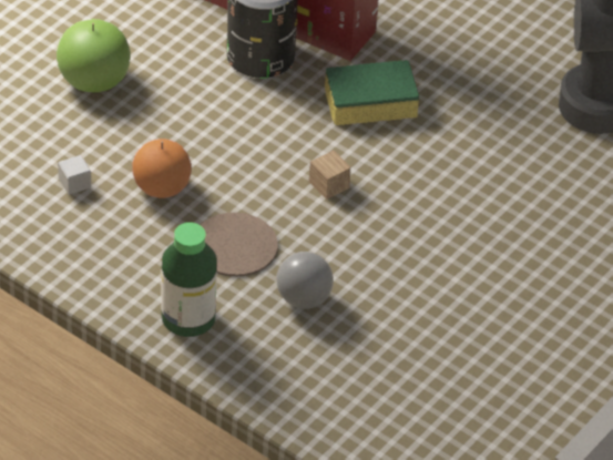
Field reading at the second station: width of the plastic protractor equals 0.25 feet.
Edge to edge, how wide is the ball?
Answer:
0.2 feet
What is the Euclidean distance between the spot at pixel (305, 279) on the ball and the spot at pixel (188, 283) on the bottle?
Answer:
0.4 feet
